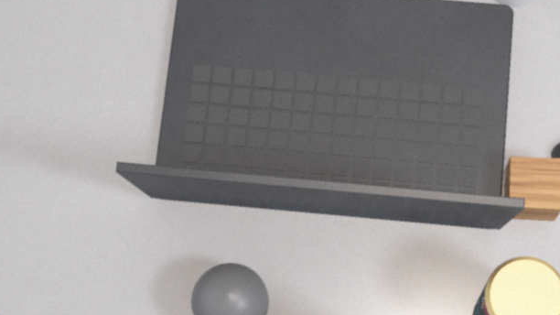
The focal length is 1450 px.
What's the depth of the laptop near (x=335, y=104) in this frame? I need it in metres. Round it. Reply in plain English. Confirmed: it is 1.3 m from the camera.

Along the camera's viewing axis, the laptop near (x=335, y=104) is 1.3 m out.

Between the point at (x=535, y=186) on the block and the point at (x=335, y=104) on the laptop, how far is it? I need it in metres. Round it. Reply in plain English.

The straight-line distance between the point at (x=335, y=104) on the laptop and the point at (x=535, y=186) on the block is 0.2 m.

